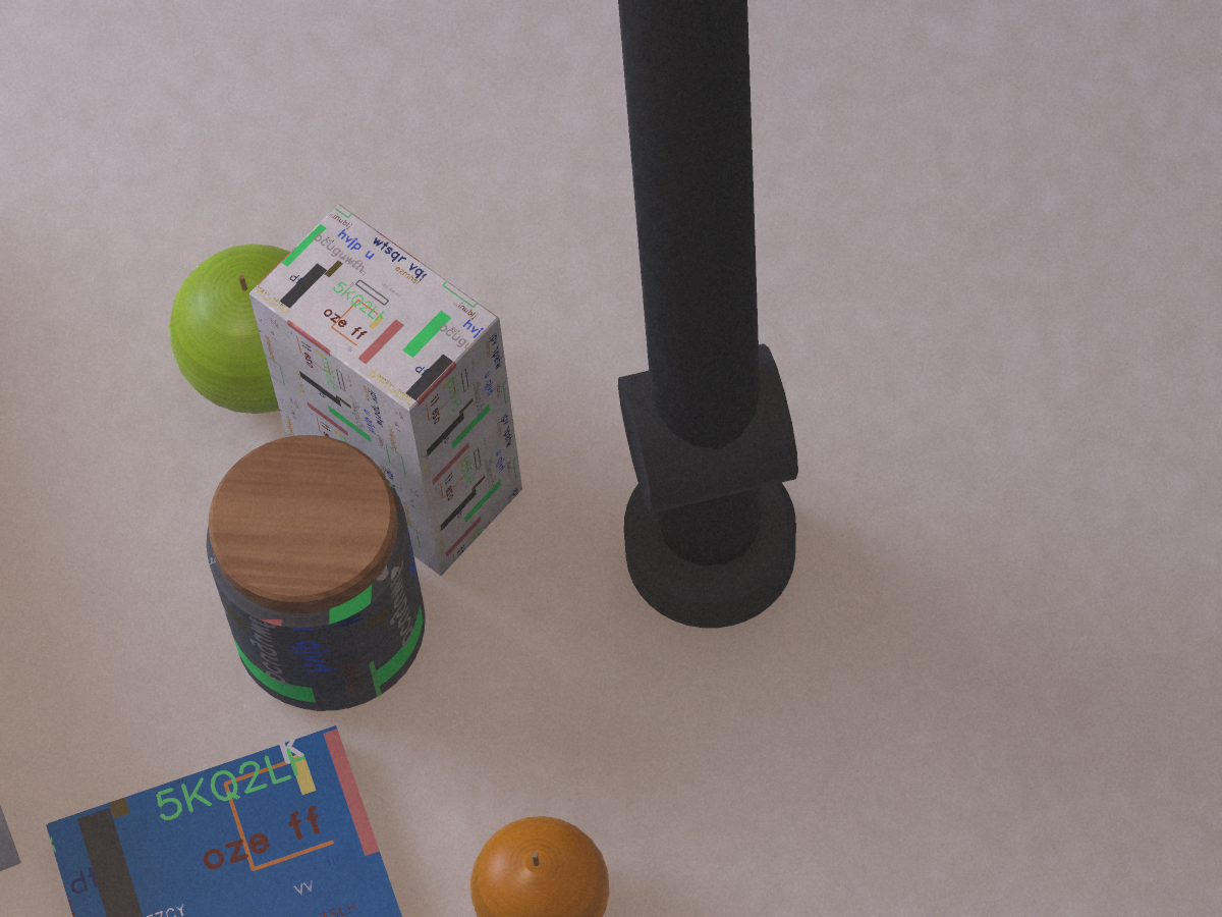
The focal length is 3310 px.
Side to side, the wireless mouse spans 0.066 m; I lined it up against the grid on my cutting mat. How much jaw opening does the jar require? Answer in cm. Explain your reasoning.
Depth ≈ 142.2 cm
Endpoints: (222, 603), (410, 541)
Size in the image = sqrt((410 - 222)^2 + (603 - 541)^2) = 198 px
Actual size = depth * size in the image / focal length = 142.2 * 198 / 3310 = 8.5 cm
